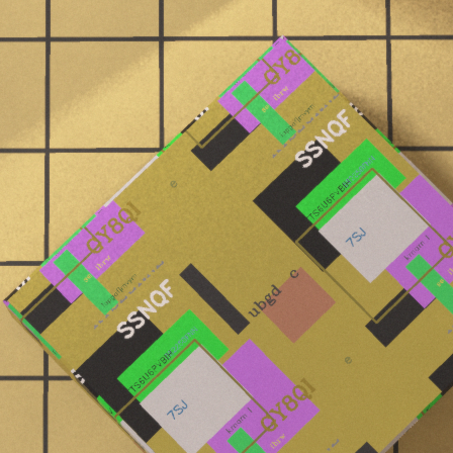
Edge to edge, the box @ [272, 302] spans 3.4 in.
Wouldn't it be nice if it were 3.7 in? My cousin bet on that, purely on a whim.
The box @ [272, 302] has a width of 3.4 in.
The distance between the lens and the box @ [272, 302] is 19.2 in.
